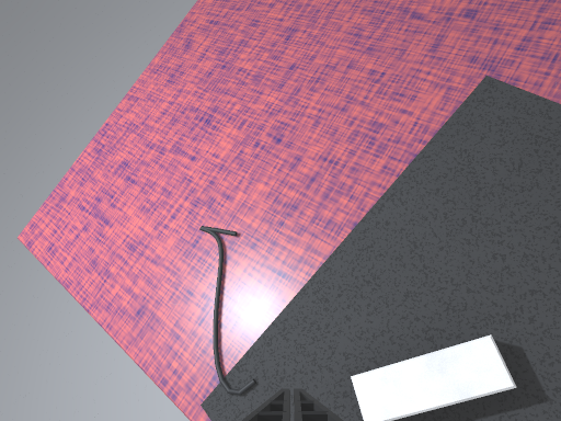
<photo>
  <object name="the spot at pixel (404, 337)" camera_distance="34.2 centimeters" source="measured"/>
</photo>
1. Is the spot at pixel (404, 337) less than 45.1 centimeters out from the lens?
Yep.
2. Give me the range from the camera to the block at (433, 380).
Around 29.9 centimeters.
